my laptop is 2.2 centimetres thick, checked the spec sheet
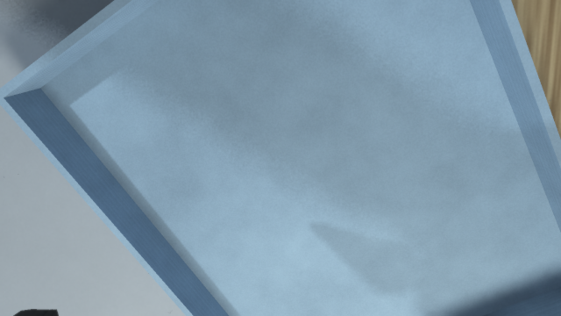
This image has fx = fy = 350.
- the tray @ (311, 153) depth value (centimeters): 18.5
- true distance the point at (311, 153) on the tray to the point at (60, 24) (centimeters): 13.8
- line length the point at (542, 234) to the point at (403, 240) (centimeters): 7.5
